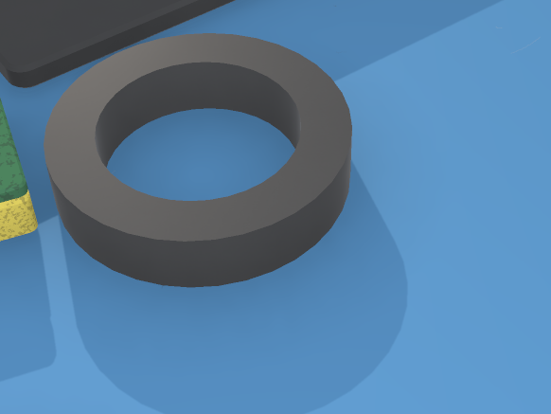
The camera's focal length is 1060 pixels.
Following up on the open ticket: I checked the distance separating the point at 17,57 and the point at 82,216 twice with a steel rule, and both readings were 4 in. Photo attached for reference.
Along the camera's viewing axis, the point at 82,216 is 13 in out.
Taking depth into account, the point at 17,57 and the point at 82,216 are 4 in apart.
